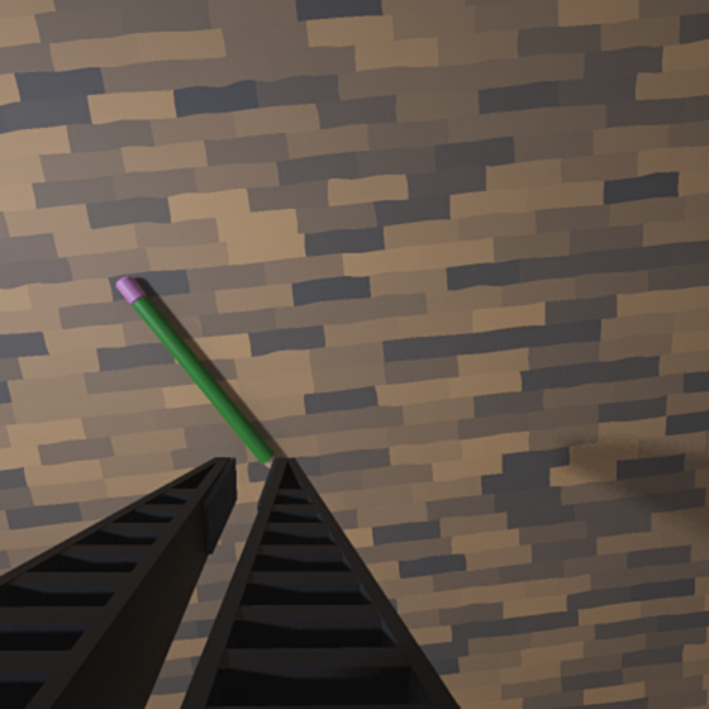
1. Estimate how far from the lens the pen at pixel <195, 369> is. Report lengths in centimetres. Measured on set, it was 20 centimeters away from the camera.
20 centimeters.
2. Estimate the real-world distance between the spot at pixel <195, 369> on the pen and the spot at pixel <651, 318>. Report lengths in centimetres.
22.8 centimeters.
